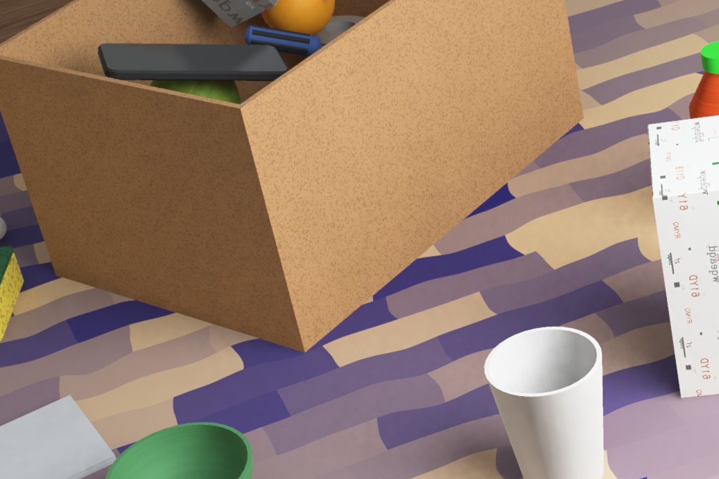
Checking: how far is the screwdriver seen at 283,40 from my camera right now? 168 cm
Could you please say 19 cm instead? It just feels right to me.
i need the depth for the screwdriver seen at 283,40 168 cm
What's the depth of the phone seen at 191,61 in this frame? 155 cm
